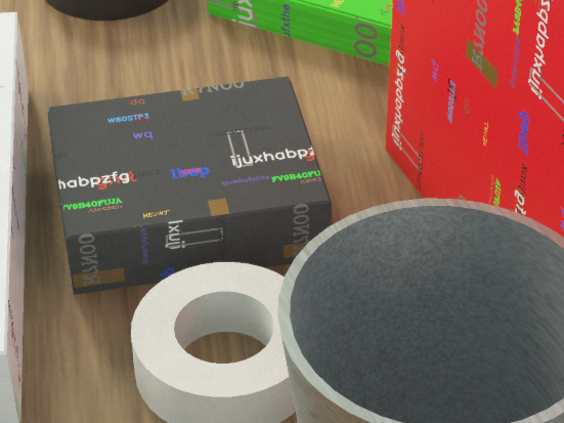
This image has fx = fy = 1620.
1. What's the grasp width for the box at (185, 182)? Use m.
about 0.09 meters
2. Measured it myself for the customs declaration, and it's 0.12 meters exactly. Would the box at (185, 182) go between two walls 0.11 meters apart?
no
